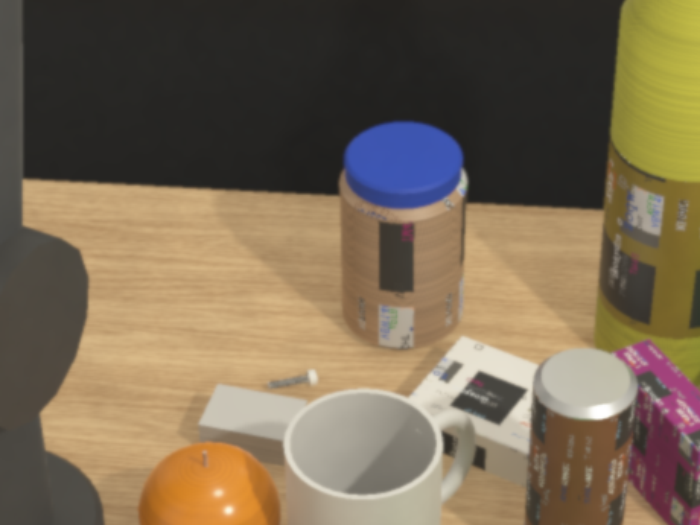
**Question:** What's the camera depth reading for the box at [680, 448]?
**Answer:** Approx. 1176 mm

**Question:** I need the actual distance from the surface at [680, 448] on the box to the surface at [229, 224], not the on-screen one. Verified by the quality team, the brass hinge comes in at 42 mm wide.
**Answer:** Approx. 386 mm

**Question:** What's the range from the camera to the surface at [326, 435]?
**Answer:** Approx. 1176 mm

